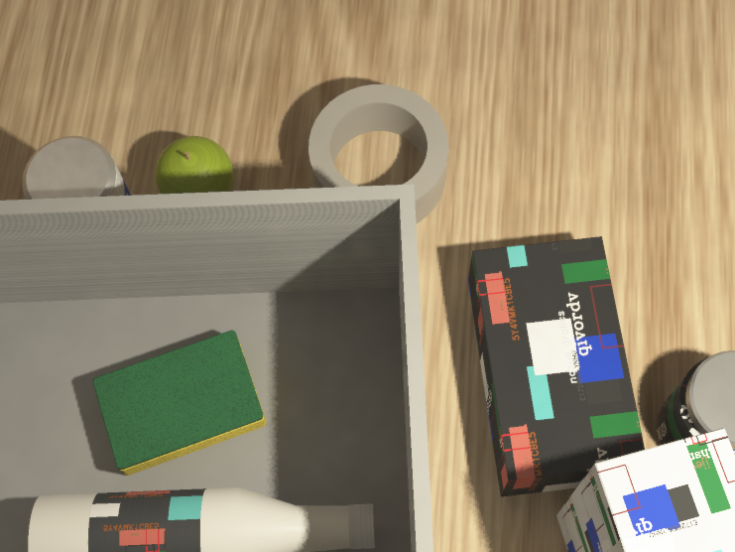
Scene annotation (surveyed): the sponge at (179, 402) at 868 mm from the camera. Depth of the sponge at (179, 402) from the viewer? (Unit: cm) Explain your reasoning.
Depth ≈ 86.8 cm (as stated)
There's nothing to calculate: the depth is 86.8 cm.
